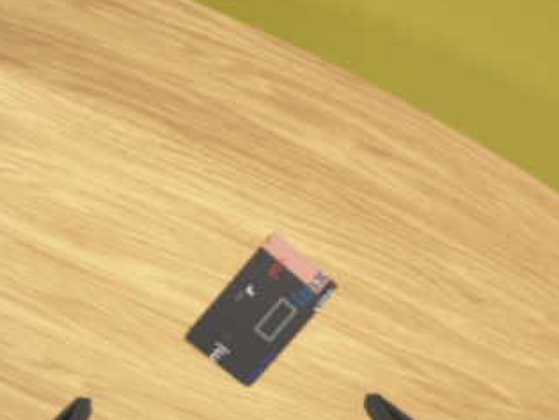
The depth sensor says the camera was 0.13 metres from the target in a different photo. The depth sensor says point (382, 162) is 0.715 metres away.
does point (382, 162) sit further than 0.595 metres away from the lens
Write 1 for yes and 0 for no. 1
